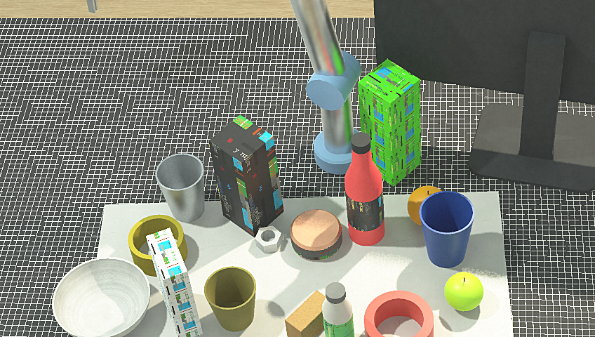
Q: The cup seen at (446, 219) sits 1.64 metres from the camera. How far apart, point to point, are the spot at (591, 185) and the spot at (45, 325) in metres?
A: Straight line: 0.74 metres.
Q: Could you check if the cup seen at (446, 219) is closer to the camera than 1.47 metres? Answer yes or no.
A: no
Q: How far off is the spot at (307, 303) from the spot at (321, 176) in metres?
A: I get 0.24 metres.
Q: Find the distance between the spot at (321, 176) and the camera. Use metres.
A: It's 1.76 metres away.
